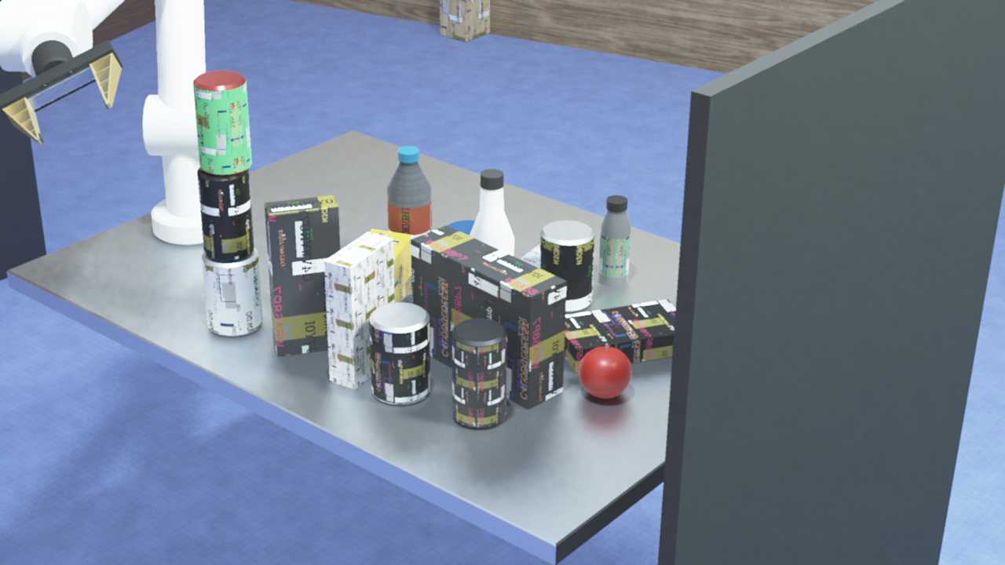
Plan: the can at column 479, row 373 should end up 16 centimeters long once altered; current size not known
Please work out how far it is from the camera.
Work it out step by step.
True span ≈ 13.5 cm
Opposite edges: (479, 318), (479, 428)
Span in pixels = 428 - 318 = 110 px
Focal length ≈ 1570 px
Depth = focal length × true span / span in pixels = 1570 × 13.5 / 110 = 192.7 cm
